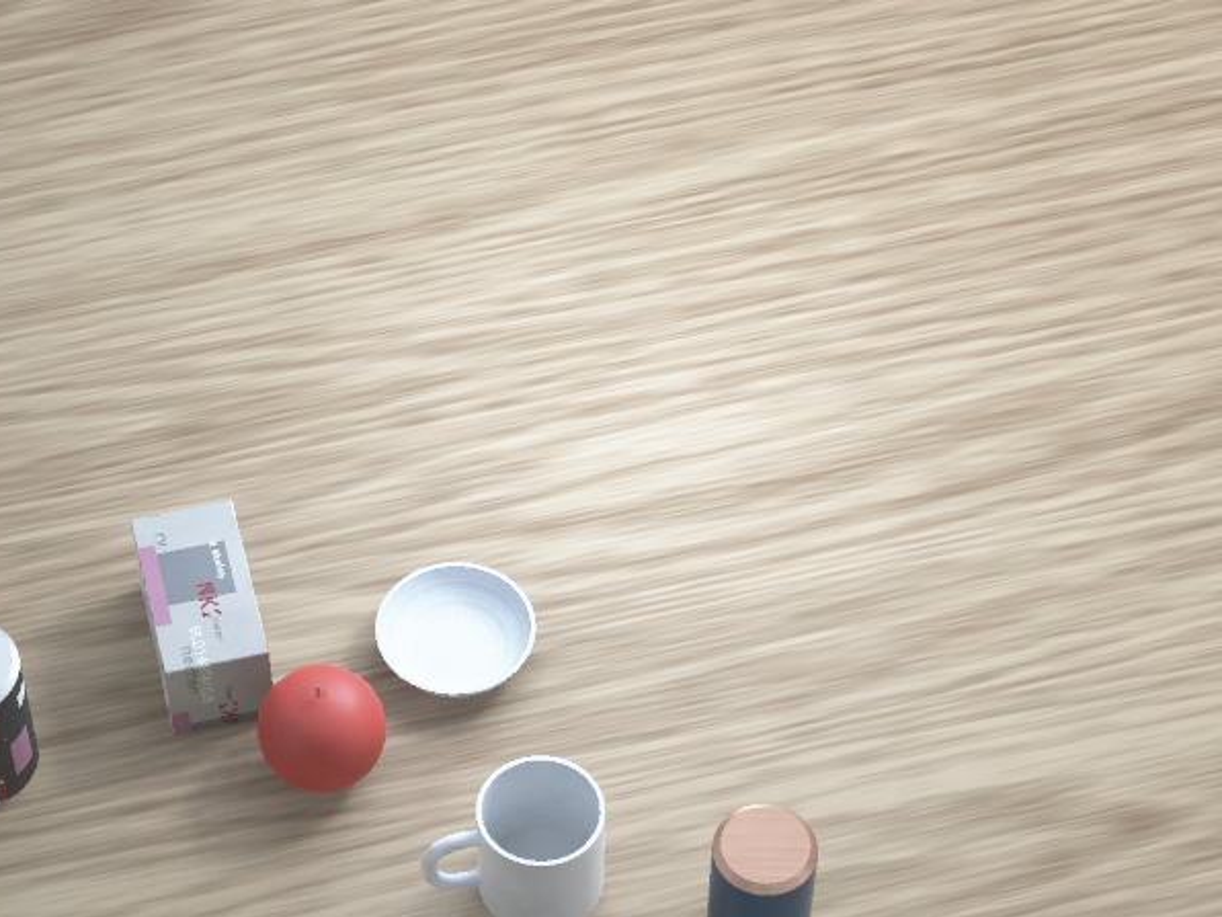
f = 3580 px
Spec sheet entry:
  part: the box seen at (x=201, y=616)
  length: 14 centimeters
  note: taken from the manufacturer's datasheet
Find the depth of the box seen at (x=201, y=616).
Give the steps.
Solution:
Actual span = 14.0 cm (given)
Opposite edges: (180, 511), (228, 725)
Span in the image = √((228 - 180)² + (725 - 511)²) = 219 px
Distance from the camera = focal length × actual span / span in the image = 3580 × 14.0 / 219 = 228.9 cm
